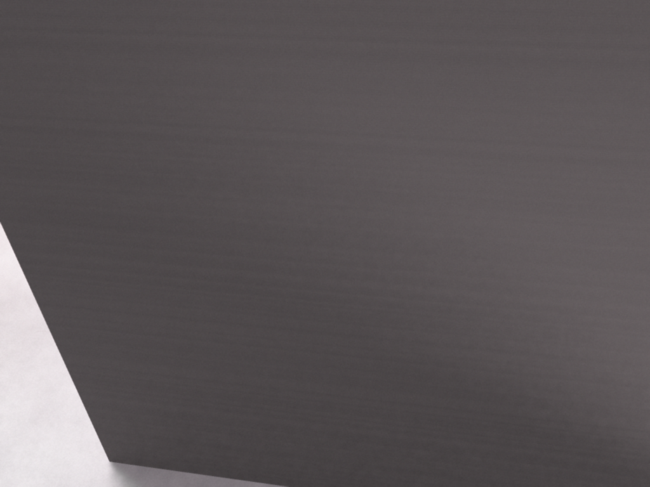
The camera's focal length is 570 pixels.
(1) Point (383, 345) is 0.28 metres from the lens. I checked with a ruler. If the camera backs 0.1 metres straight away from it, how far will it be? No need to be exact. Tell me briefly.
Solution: That comes to 0.38 metres.
